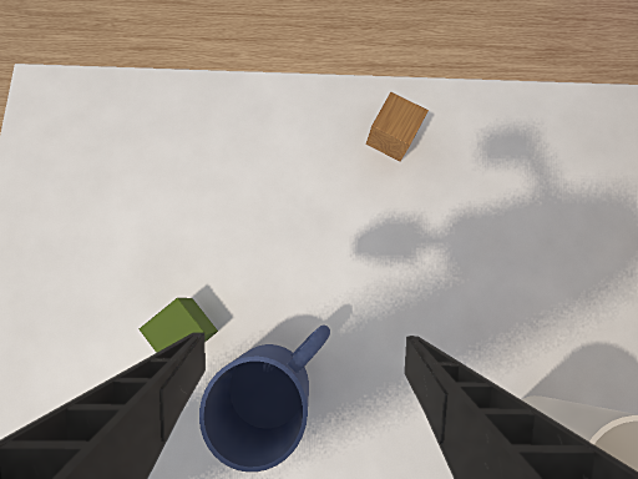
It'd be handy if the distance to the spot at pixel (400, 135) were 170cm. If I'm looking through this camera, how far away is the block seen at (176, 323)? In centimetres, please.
27.8cm
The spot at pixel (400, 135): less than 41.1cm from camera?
yes
